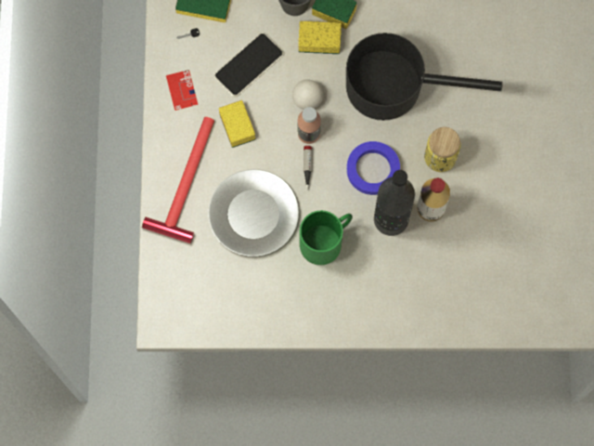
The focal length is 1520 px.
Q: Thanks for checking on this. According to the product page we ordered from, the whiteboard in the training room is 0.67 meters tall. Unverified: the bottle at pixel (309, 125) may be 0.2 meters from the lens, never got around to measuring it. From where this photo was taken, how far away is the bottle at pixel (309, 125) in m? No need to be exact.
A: 3.2 meters
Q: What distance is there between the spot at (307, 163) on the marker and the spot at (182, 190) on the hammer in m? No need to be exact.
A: 0.3 meters
